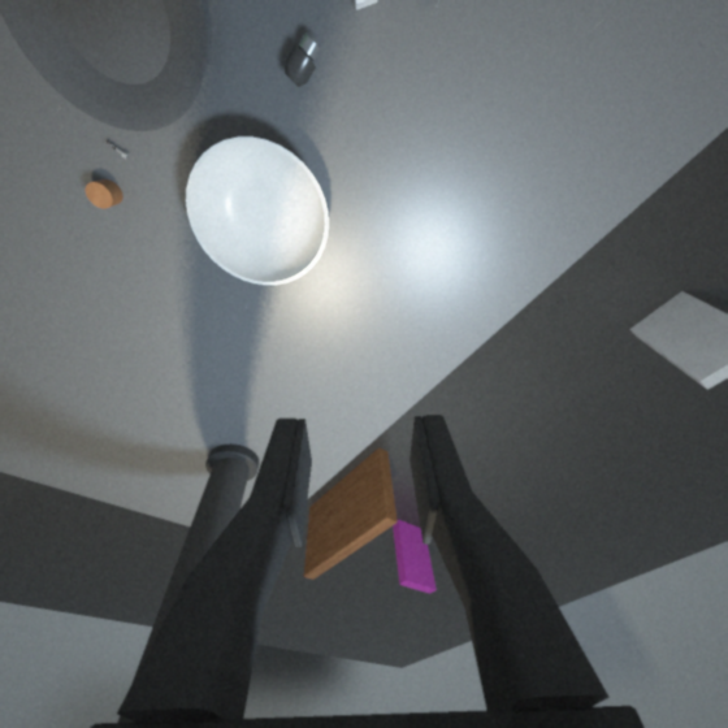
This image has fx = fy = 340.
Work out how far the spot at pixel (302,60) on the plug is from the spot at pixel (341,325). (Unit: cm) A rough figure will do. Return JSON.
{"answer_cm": 27}

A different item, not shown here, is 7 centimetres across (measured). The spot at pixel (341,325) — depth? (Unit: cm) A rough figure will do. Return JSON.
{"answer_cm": 46}

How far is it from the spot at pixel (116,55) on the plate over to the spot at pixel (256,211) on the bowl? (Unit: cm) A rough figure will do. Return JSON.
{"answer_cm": 16}

